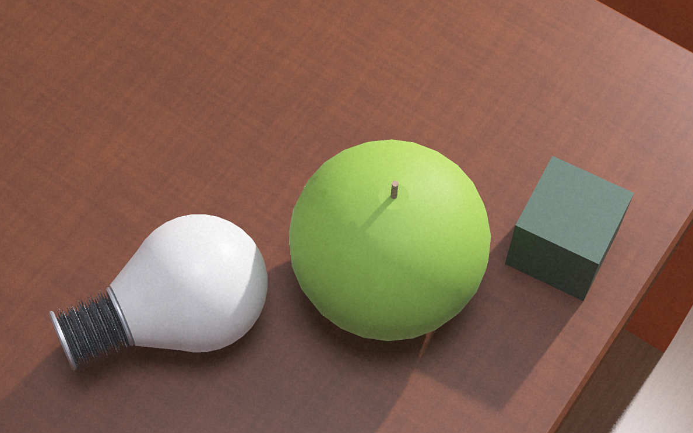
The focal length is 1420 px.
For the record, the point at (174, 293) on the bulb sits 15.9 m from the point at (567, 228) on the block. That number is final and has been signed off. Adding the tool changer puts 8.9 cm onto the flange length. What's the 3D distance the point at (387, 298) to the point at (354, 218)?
Estimated: 3.2 cm.
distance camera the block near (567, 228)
Approximately 57 cm.
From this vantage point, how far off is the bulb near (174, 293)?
Maybe 53.9 cm.
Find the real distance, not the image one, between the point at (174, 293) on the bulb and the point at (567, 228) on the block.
That 15.9 m doesn't fit this picture. I'd estimate 15.9 cm.
